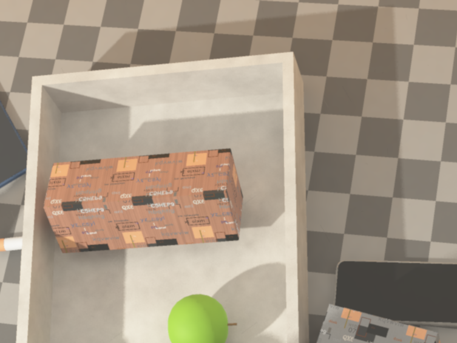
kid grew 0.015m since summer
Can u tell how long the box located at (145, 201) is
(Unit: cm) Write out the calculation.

Depth: about 149.9 cm
Edge pixels: (45, 210), (241, 193)
Size in pixels = sqrt((241 - 45)^2 + (210 - 193)^2) = 197 px
Focal length: about 1390 px
Real size = depth * size in pixels / focal length = 149.9 * 197 / 1390 = 21.2 cm
